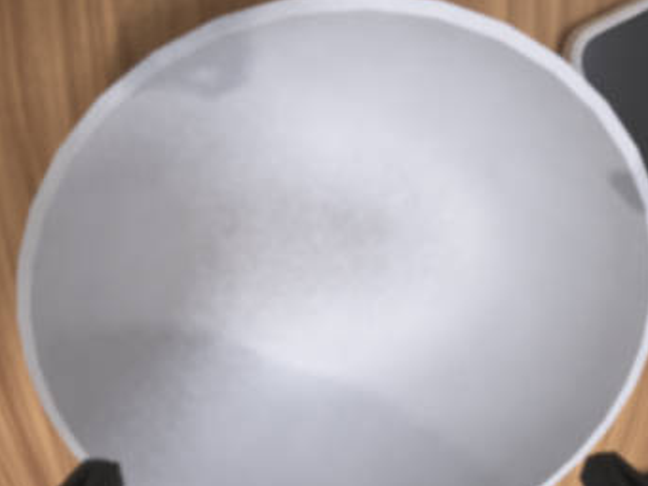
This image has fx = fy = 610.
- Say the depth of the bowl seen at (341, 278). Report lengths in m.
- 0.165 m
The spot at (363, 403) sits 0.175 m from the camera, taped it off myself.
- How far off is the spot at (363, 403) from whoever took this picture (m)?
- 0.175 m
